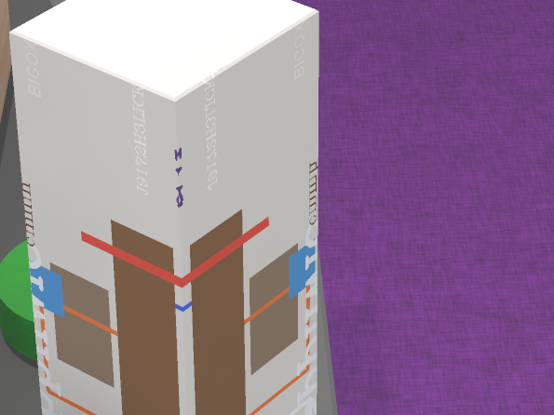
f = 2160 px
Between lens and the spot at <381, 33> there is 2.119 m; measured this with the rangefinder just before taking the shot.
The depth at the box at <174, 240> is 0.479 m.
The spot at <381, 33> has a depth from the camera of 2.119 m.
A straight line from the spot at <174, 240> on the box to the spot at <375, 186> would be 1.419 m long.
